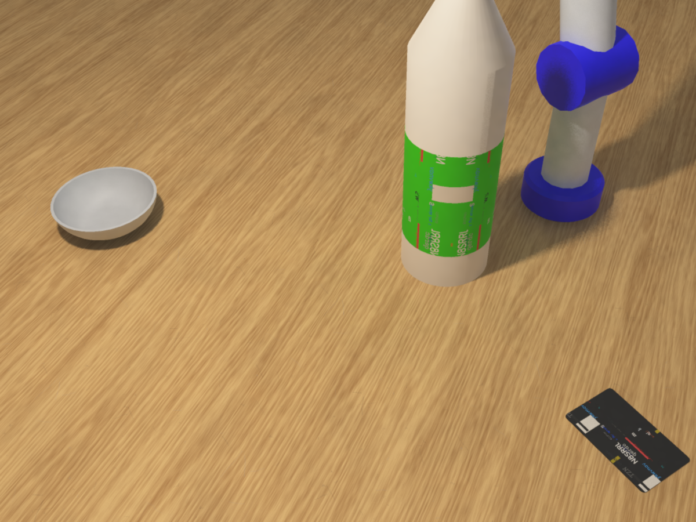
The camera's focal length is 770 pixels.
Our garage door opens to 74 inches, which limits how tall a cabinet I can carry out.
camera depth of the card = 24 inches
